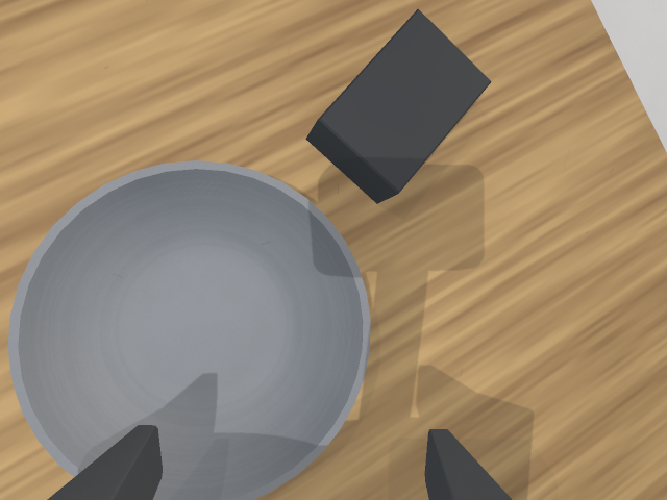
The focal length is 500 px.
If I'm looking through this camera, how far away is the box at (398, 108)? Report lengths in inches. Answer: ~8 in
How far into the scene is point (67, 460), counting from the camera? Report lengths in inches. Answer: ~6.5 in
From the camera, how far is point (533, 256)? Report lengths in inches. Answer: ~9.7 in
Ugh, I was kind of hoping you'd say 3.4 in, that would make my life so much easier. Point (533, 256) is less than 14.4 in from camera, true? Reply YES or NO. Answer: YES
